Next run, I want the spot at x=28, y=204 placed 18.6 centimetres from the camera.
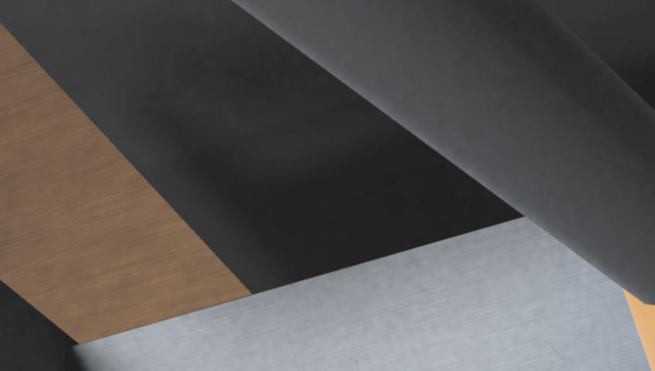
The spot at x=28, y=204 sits 222.3 centimetres from the camera.
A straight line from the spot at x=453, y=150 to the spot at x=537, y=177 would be 3.2 centimetres long.
